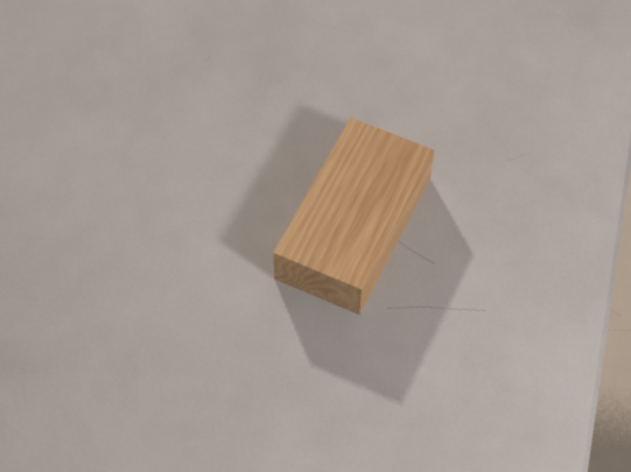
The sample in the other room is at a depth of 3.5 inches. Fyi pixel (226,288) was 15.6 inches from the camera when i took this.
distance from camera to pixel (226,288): 15.6 inches.
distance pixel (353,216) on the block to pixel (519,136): 2.6 inches.
